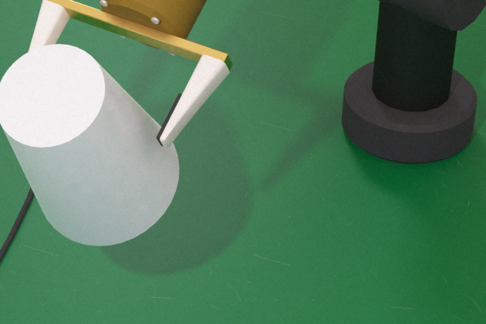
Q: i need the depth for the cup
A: Around 92.1 cm.
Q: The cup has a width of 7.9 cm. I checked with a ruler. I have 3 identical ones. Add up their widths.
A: 23.7 cm.
